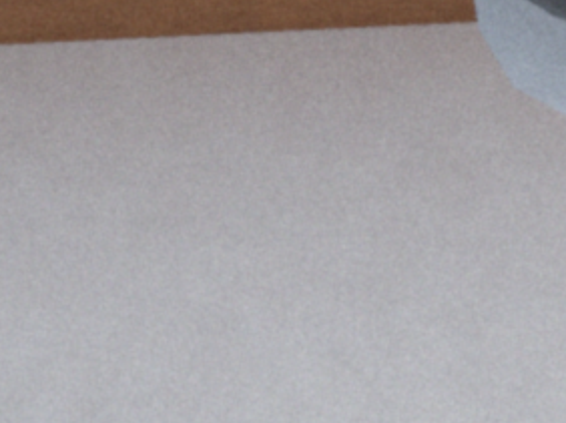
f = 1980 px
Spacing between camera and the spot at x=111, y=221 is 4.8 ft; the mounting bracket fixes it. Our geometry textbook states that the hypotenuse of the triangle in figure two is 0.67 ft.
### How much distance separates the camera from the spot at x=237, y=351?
The depth is 3.8 ft.

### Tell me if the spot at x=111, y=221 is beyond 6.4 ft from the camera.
Nope.

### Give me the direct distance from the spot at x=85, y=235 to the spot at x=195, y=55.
It comes to 2.8 ft.

